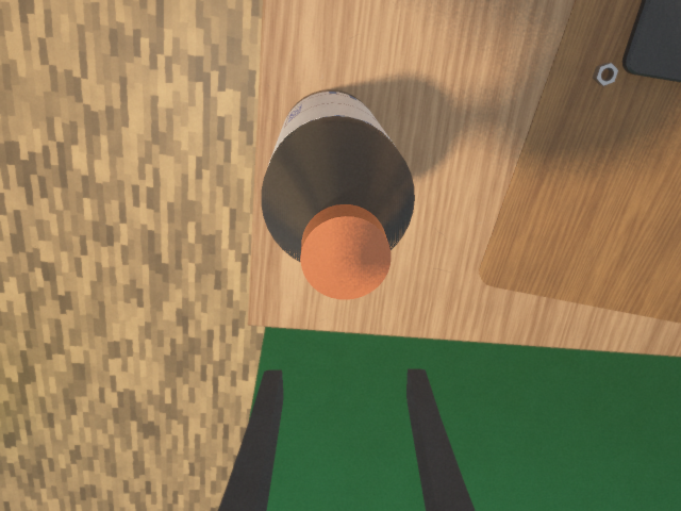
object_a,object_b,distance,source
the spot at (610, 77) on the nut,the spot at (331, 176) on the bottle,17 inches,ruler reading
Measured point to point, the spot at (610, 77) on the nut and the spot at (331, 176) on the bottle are 17 inches apart.
